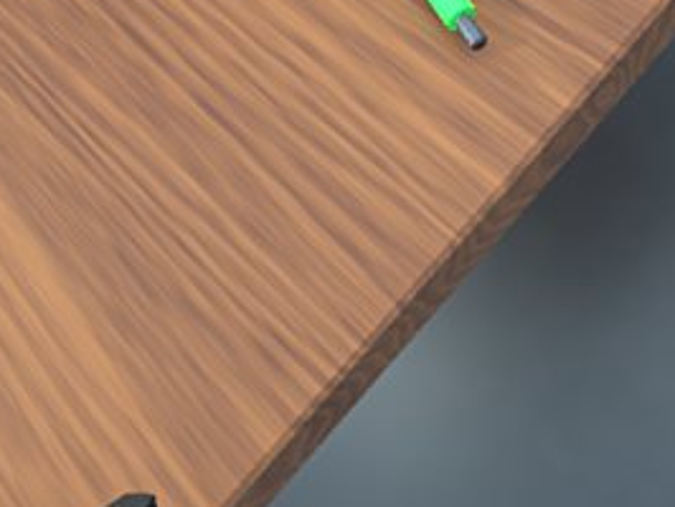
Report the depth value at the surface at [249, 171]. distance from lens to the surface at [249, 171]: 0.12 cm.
0.12 cm can't be right. It looks like about 23 cm.
